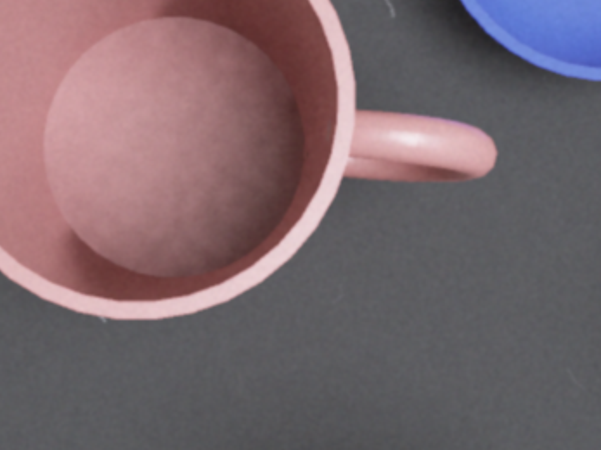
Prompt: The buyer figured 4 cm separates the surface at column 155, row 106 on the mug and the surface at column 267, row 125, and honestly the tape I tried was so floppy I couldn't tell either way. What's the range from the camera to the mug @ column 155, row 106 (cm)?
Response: 27.2 cm.

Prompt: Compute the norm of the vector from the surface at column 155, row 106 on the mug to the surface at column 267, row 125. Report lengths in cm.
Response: 3.2 cm.

